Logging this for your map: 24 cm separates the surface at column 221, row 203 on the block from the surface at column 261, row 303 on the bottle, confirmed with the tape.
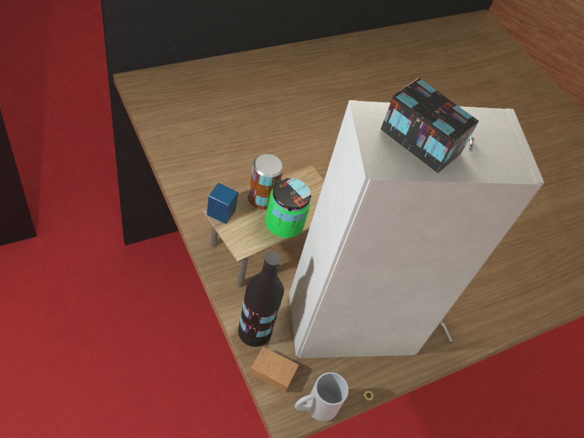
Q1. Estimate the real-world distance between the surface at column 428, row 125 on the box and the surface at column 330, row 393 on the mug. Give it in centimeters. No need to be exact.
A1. About 68 cm

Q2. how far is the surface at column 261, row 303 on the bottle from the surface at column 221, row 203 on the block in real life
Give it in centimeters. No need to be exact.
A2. 24 cm

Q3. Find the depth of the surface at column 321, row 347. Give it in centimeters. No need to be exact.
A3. About 135 cm

